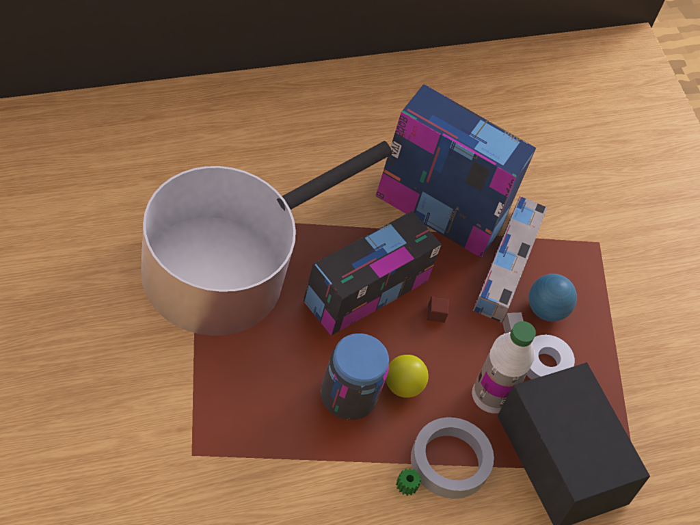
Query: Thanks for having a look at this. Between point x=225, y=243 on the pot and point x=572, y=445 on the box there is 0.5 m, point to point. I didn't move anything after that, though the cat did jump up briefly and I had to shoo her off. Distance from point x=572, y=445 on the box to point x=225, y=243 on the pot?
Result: 0.5 m
